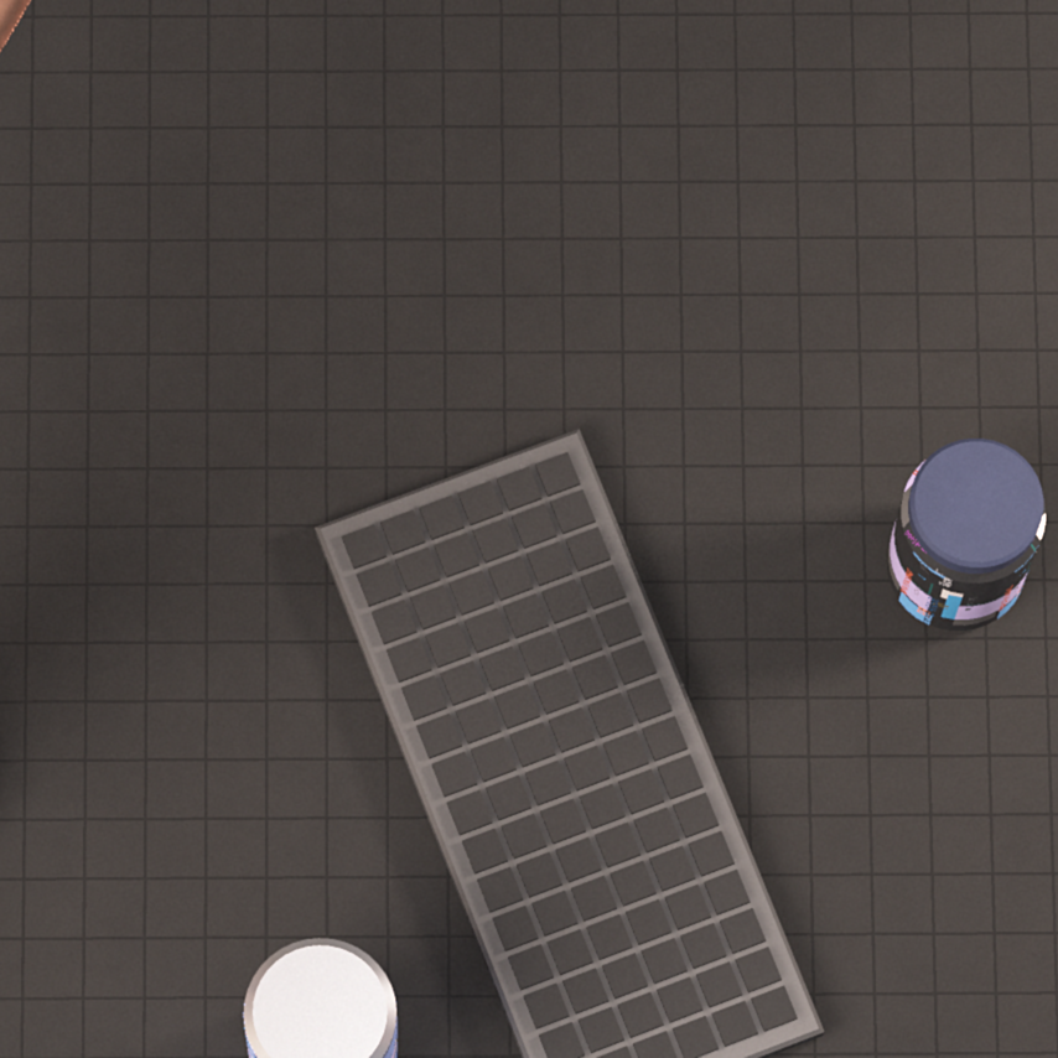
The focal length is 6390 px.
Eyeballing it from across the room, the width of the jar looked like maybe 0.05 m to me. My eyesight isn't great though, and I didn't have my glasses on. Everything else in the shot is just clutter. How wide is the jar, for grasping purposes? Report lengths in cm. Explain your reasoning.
Depth ~ 283.7 cm
Opposite edges: (898, 512), (1034, 557)
Size in the image = sqrt((1034 - 898)**2 + (557 - 512)**2) = 143 px
True size = depth * size in the image / focal length = 283.7 * 143 / 6390 = 6.3 cm
